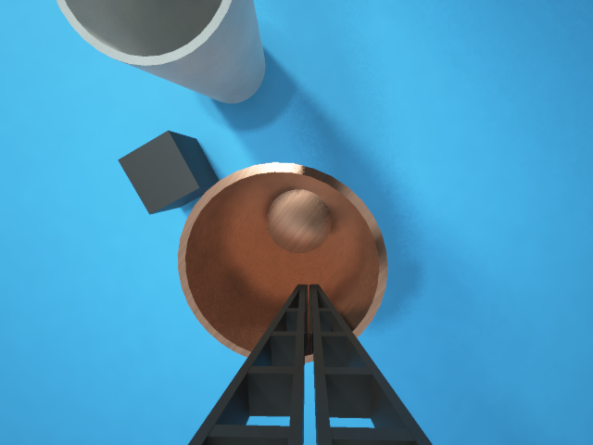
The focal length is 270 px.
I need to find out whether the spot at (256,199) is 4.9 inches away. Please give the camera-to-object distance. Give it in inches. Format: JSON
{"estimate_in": 5.9}
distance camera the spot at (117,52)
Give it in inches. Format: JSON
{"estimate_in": 3.8}
